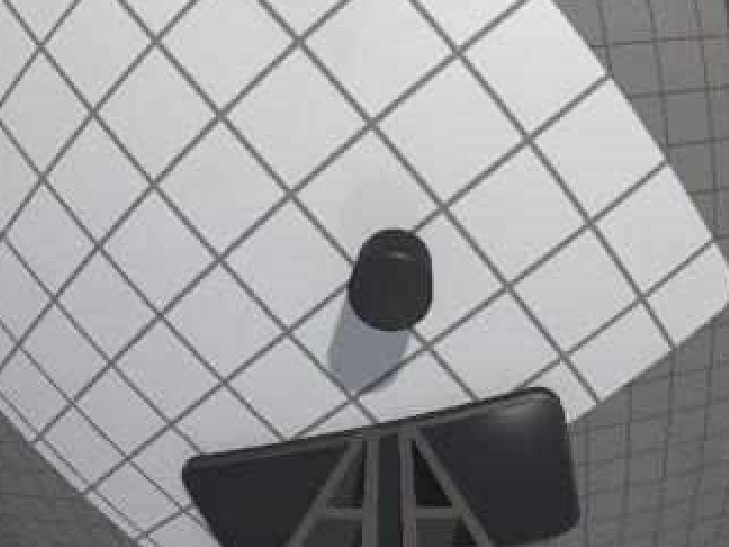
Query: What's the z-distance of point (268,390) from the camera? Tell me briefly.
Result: Somewhere near 0.208m.
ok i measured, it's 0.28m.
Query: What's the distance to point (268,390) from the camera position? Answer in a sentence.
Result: It's 0.28m away.
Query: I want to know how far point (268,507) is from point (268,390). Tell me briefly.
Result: Straight line: 0.073m.
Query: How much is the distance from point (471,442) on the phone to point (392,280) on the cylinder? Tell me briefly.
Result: 0.105m
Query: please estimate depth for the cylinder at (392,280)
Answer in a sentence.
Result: The depth is 0.215m.
